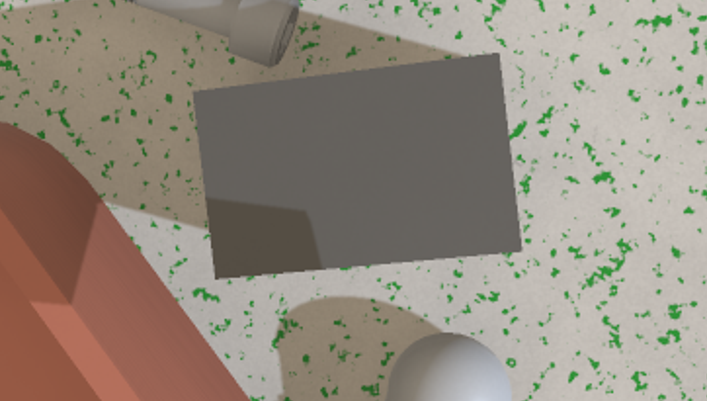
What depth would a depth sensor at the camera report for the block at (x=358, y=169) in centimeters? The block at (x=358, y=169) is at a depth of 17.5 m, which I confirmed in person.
That 17.5 m doesn't fit this picture. I'd estimate 17.5 centimetres.

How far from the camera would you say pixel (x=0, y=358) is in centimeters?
Its depth is about 22.5 centimetres.

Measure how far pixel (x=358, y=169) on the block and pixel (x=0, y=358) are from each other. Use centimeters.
Looks like 10.2 centimetres.

